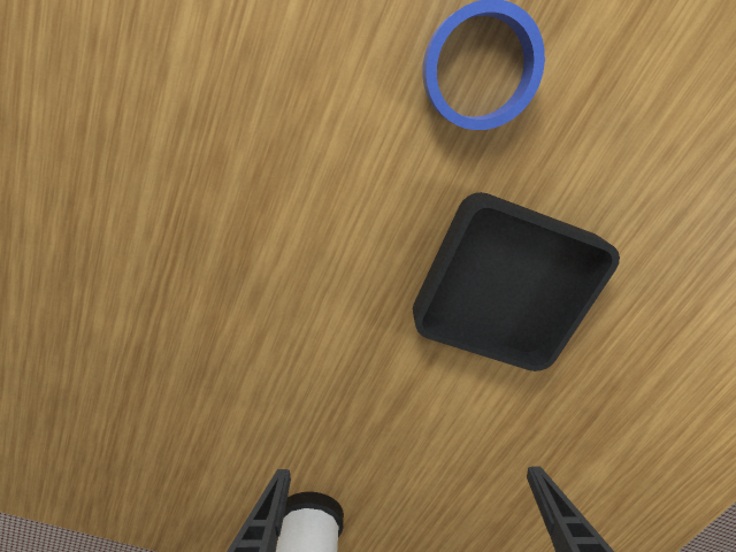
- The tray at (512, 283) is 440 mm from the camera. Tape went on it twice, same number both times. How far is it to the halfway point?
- That would be 220 mm.
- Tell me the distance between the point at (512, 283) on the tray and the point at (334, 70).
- 262 mm
